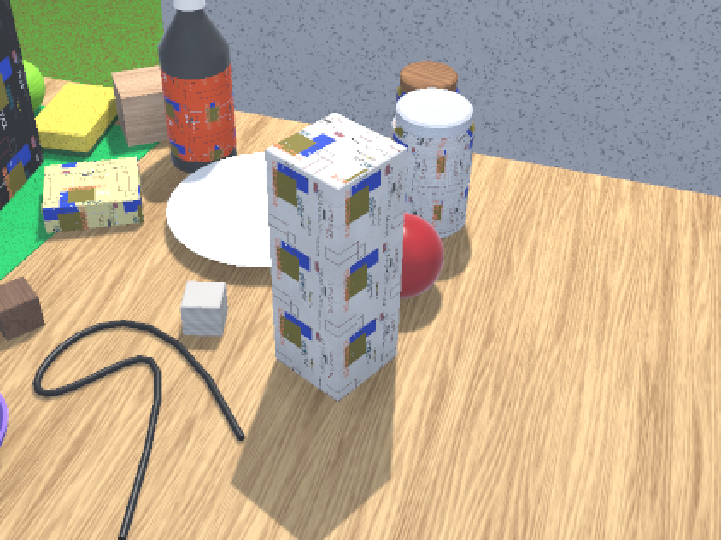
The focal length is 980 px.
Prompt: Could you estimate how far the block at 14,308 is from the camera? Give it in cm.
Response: 80.5

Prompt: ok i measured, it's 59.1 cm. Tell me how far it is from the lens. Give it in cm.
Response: 59.1

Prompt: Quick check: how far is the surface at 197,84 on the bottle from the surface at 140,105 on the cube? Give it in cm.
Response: 7.8

